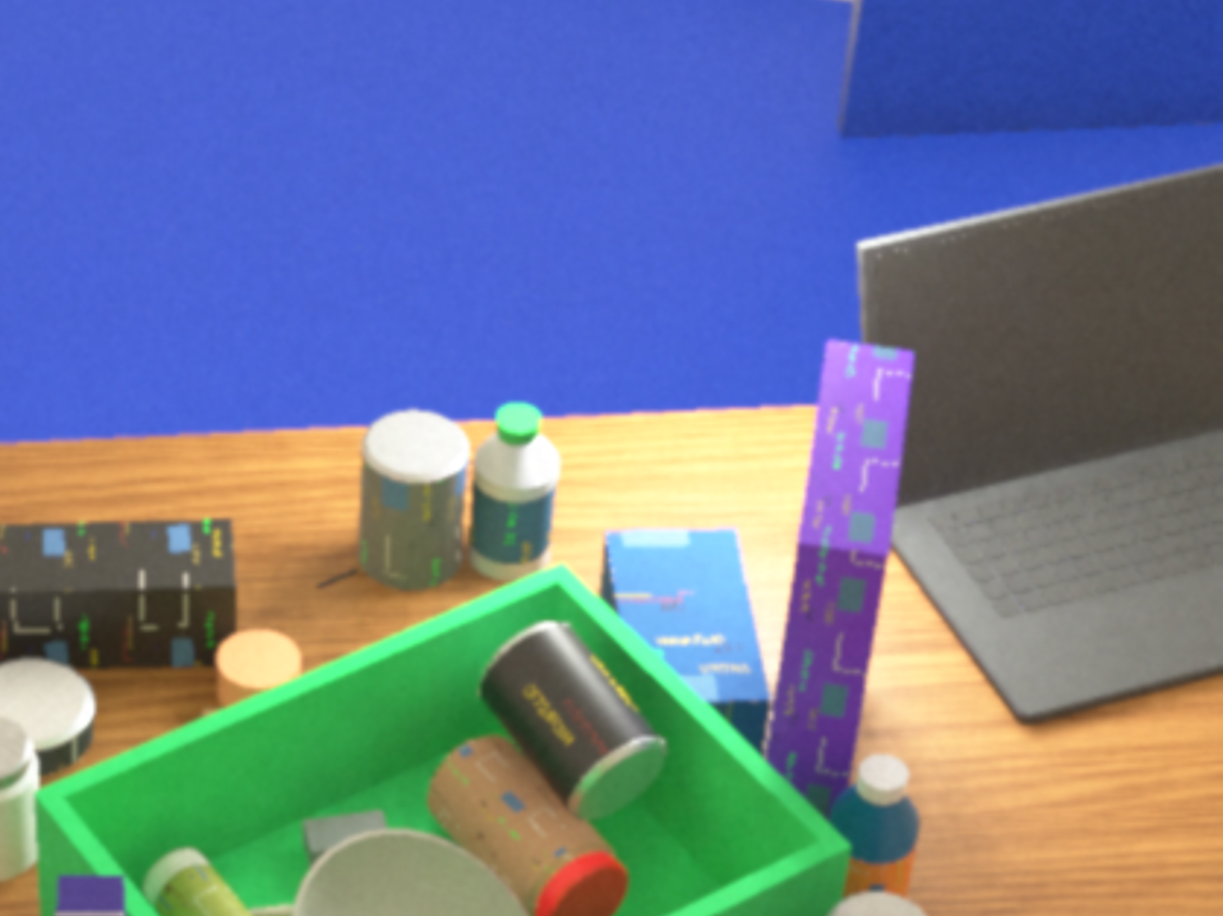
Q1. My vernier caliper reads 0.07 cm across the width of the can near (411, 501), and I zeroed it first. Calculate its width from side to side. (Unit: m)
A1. Roughly 0.07 m. The 0.07 cm figure must have the wrong number or unit.

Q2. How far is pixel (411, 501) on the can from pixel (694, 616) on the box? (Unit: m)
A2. Approximately 0.21 m

